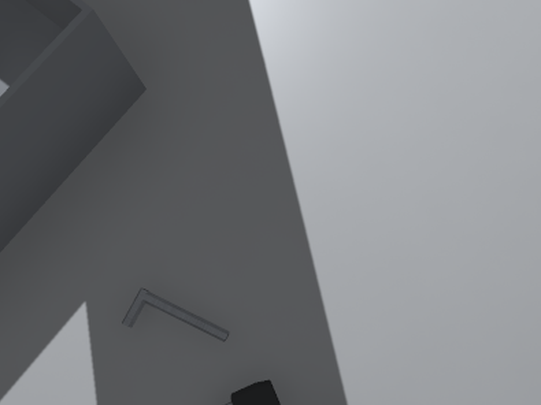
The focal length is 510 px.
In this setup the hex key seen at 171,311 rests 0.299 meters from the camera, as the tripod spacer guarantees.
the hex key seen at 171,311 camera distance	0.299 meters
